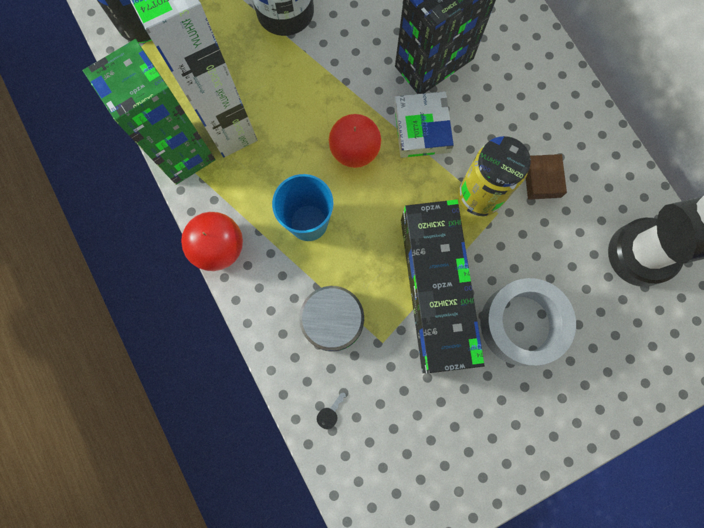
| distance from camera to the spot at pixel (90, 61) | 150 cm |
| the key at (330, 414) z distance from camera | 74 cm |
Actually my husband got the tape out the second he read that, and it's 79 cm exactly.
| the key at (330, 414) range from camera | 79 cm |
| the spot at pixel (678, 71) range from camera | 79 cm |
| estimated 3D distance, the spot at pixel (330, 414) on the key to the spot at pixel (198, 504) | 78 cm |
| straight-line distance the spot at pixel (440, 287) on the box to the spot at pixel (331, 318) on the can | 16 cm |
